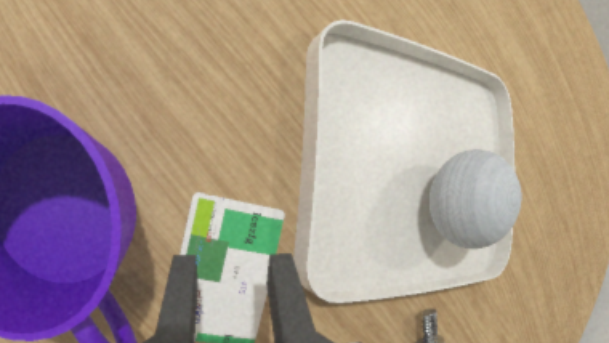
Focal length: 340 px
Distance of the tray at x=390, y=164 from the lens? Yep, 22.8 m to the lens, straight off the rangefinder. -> I think there's been a mix-up: it looks like 22.8 centimeters, not 22.8 m.
